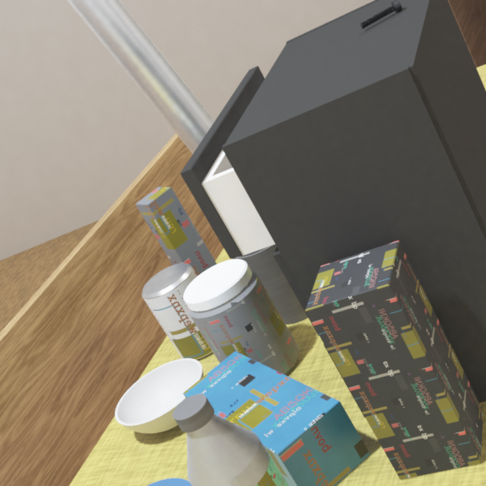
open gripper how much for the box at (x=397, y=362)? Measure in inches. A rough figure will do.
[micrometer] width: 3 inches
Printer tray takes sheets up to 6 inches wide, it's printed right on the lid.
3 inches
